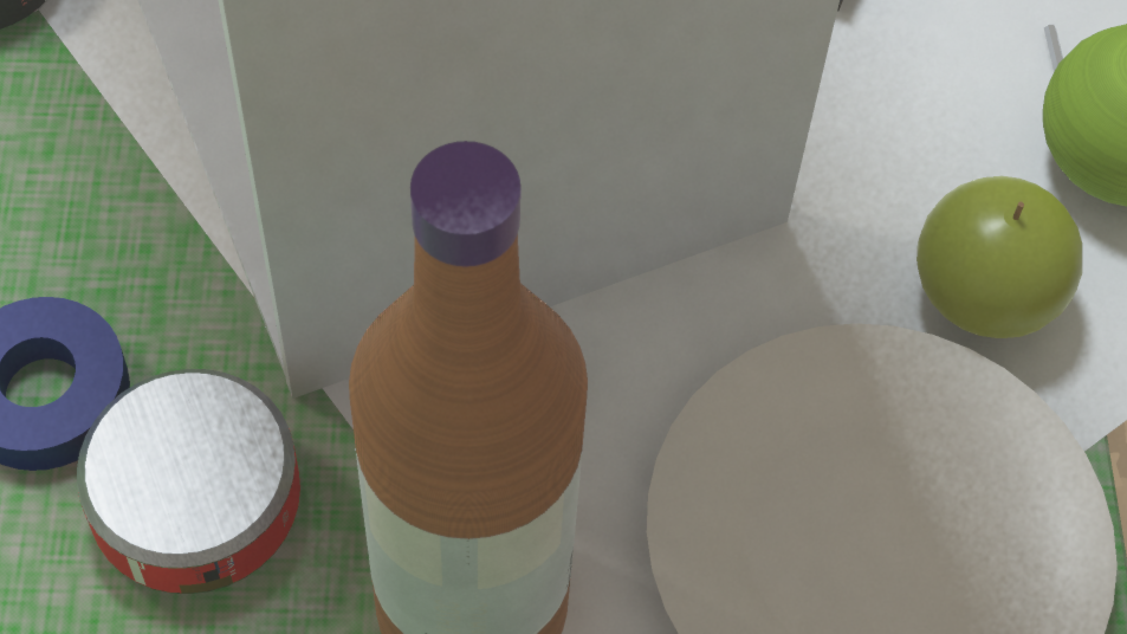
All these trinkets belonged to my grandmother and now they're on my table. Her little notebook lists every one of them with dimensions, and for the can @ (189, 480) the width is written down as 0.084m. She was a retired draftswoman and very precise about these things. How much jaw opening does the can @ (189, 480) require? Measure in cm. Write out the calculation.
True size = 8.4 cm (as stated)
No estimate is needed, so the answer is 8.4 cm.
